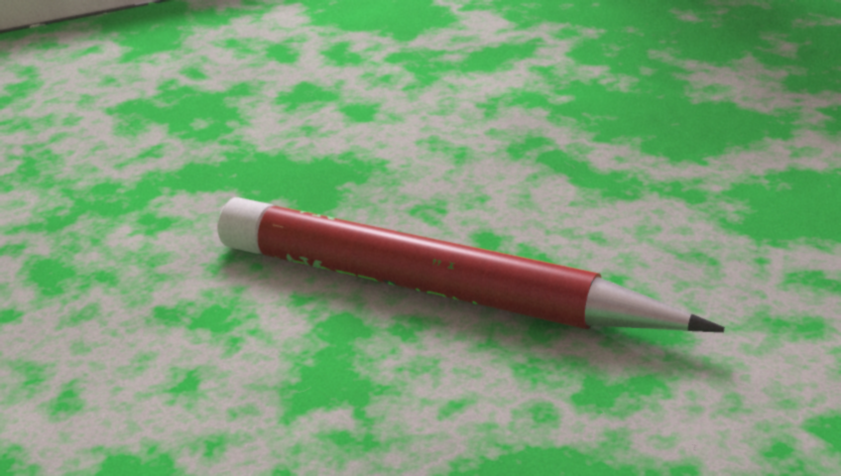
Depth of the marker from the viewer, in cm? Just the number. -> 27.7
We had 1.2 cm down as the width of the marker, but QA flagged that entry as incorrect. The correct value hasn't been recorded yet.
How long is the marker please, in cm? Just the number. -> 13.3
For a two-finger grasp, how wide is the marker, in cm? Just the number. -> 1.3
